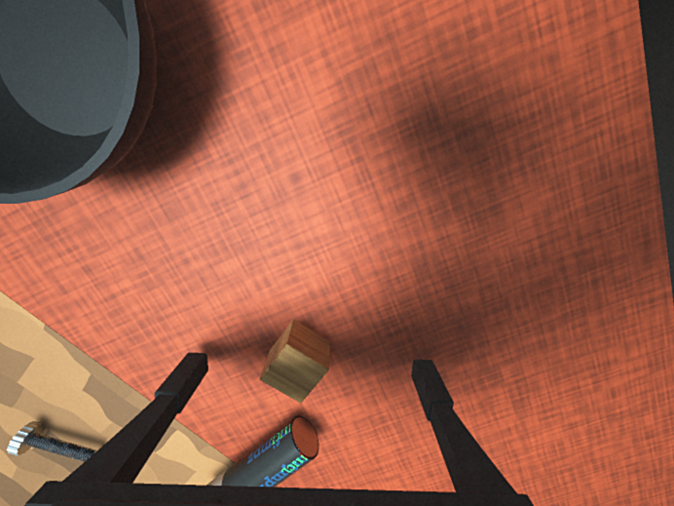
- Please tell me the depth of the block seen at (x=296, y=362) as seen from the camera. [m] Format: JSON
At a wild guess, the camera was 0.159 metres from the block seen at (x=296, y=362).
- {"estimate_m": 0.119}
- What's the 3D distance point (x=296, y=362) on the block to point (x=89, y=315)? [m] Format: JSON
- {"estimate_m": 0.106}
